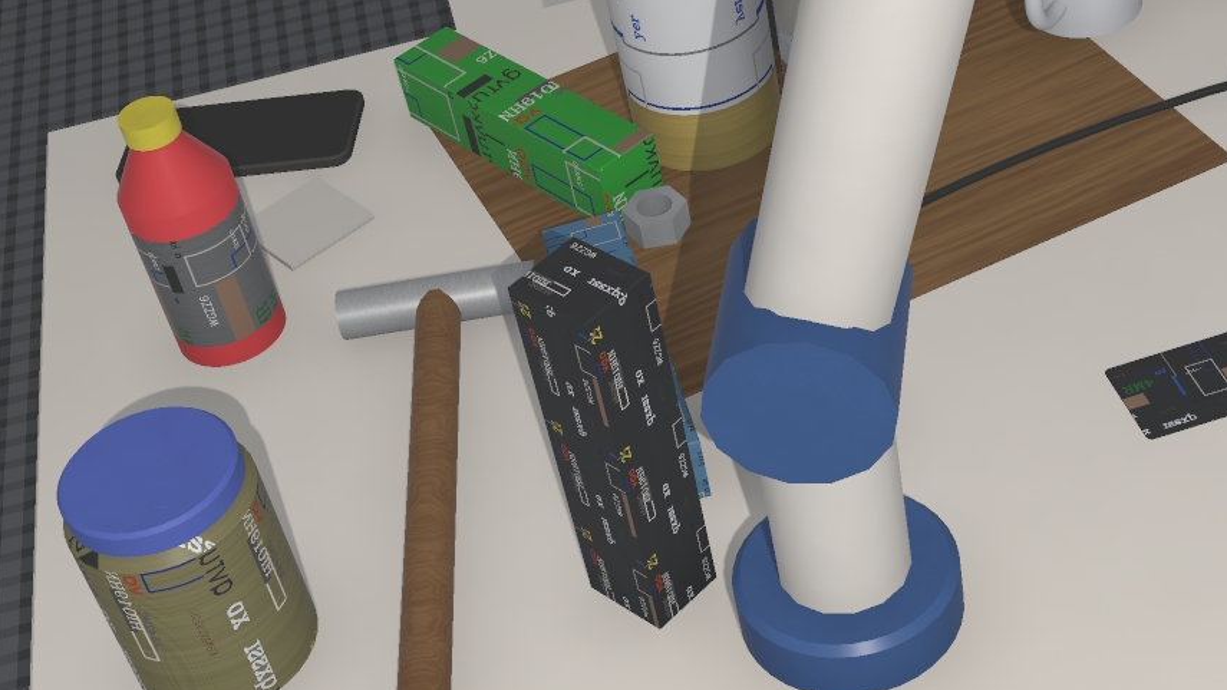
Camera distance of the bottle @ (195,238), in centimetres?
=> 113.3
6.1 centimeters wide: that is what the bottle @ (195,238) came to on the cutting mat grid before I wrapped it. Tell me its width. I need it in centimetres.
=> 6.1
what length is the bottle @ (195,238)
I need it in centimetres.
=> 15.6
